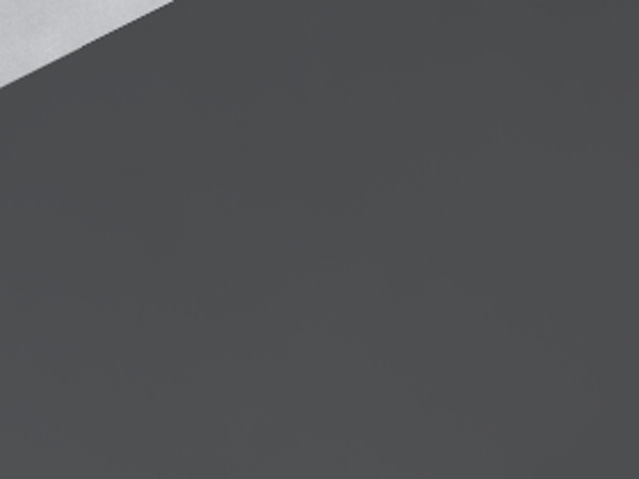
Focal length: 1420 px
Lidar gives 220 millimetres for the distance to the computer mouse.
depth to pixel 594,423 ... 340 millimetres.
